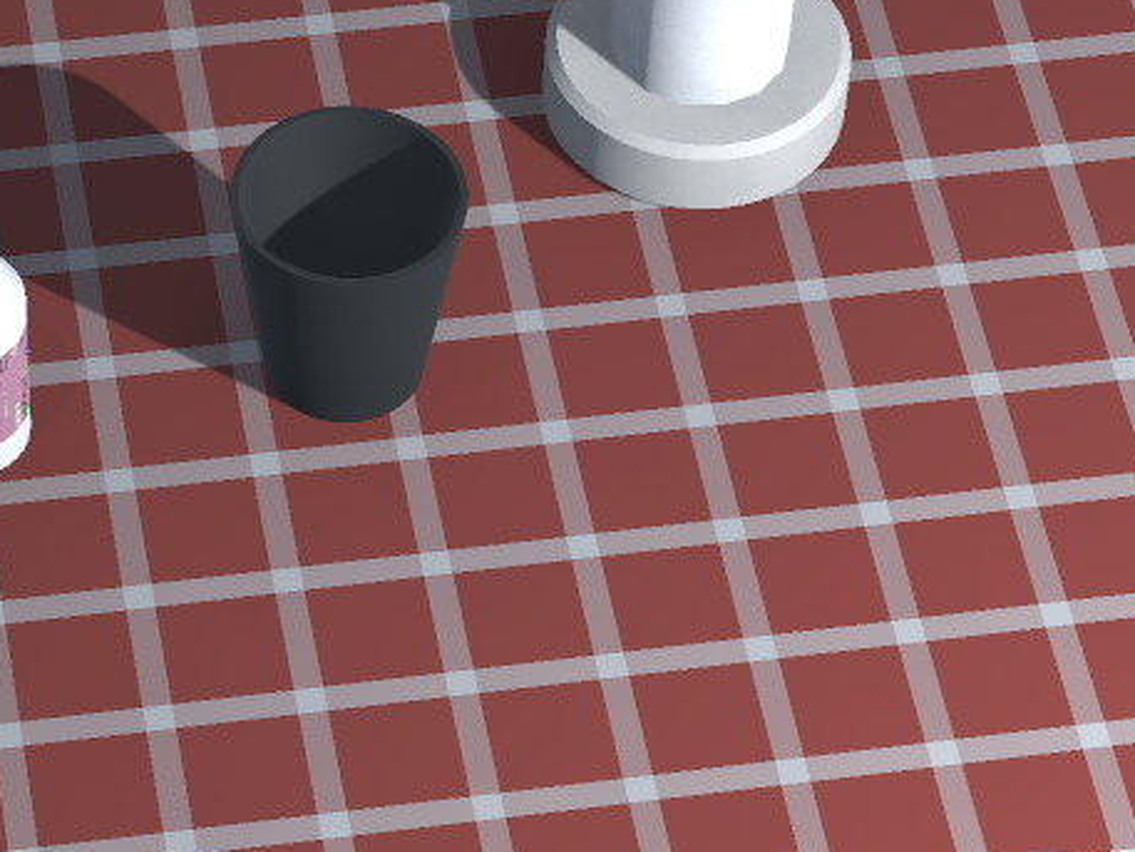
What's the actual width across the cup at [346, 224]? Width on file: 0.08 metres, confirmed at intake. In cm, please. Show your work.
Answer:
True size = 8.0 cm (as stated)
No estimate is needed, so the answer is 8.0 cm.
